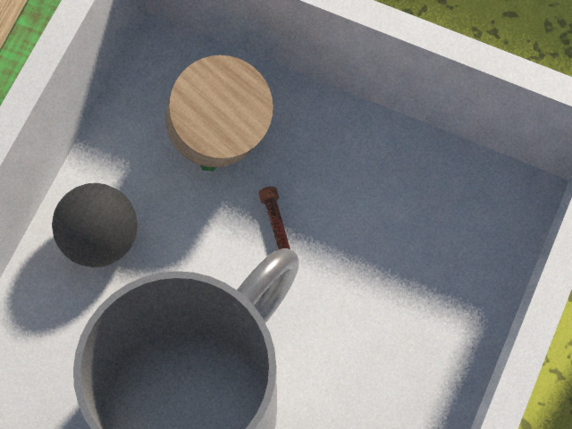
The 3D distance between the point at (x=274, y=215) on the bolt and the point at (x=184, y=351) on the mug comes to 3.1in.
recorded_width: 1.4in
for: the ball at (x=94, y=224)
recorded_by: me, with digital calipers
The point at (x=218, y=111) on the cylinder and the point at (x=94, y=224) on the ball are 2.8in apart.
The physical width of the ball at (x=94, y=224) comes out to 1.4in.
